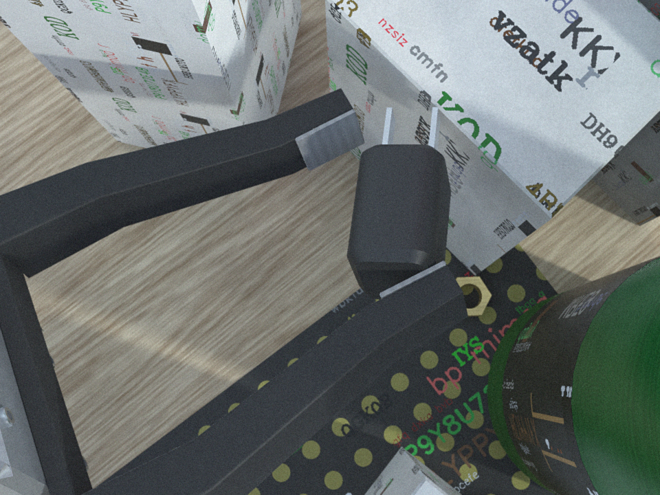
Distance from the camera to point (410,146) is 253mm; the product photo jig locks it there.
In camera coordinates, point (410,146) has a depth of 253mm.
